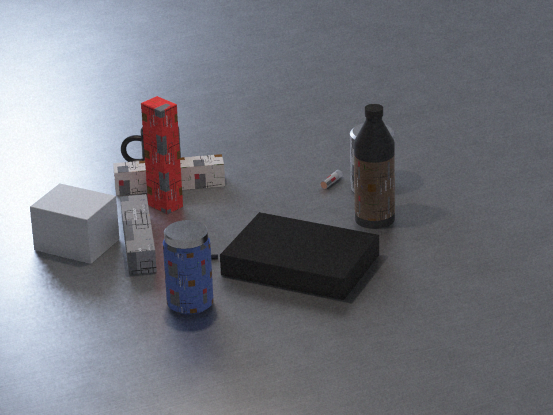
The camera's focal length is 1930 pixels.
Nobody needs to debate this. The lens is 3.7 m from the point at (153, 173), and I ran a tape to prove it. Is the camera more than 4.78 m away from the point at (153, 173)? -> No.
